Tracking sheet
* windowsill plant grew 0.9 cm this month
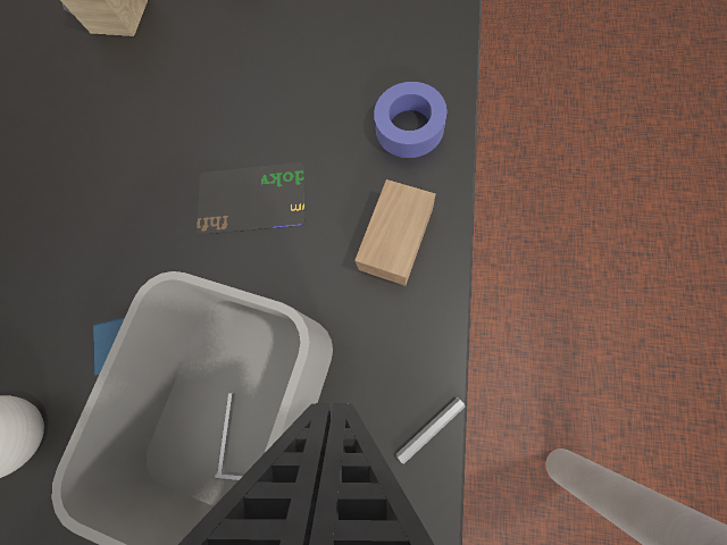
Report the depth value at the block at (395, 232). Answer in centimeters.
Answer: 25.9 cm
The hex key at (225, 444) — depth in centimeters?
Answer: 25.3 cm
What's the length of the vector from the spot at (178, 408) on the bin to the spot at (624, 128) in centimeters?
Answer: 149.4 cm
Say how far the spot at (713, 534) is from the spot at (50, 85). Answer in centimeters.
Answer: 92 cm
